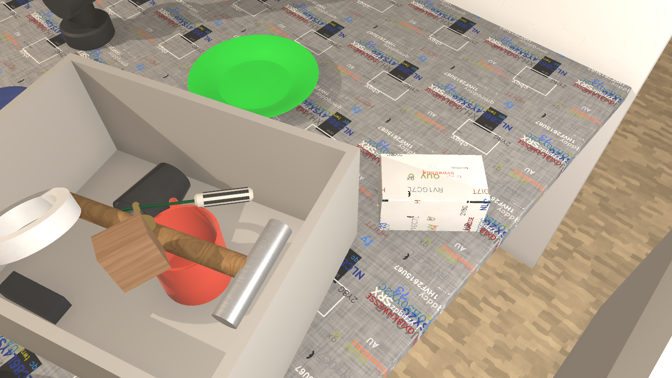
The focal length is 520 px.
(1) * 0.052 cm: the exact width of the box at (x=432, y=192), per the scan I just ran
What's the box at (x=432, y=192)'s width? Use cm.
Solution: That 0.052 cm doesn't fit this picture. I'd estimate 14 cm.
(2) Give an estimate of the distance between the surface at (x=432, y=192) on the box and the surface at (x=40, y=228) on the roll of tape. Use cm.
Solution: 44 cm
